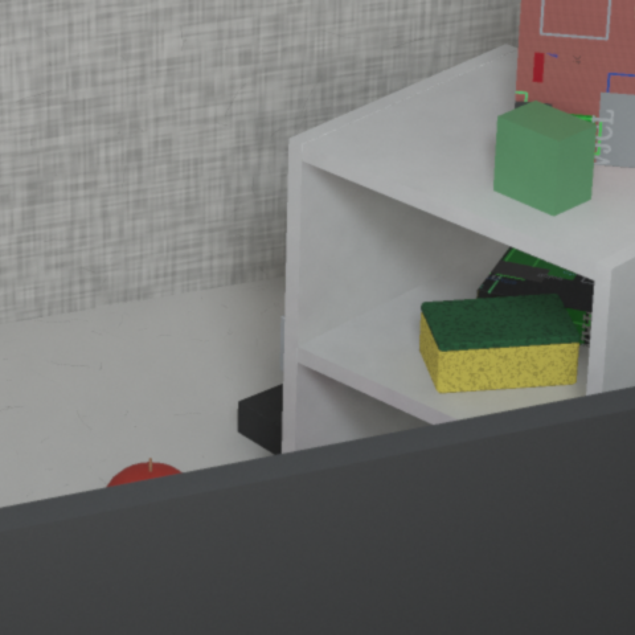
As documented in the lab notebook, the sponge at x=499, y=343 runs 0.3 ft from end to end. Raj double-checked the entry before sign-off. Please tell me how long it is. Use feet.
0.3 ft
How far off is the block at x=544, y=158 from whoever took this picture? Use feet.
5.4 ft
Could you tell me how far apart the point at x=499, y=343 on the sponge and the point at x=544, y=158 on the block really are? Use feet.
0.4 ft
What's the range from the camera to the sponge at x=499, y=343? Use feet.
5.7 ft
